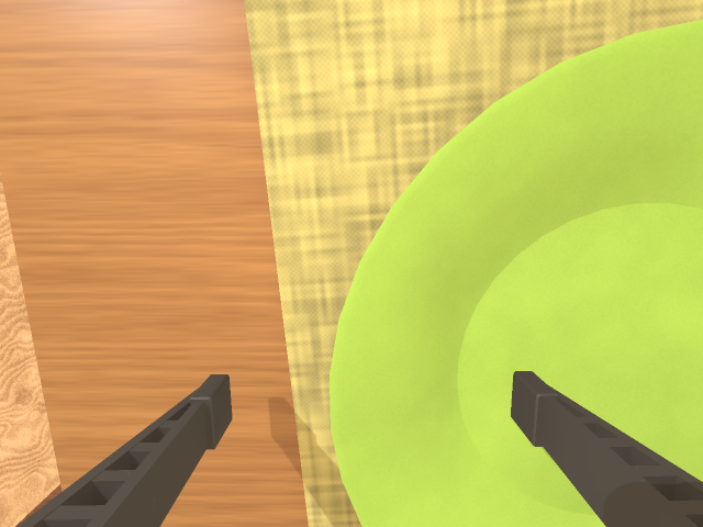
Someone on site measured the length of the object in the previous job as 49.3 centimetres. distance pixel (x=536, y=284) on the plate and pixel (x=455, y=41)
~8.7 centimetres
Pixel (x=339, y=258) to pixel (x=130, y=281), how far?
~8.1 centimetres
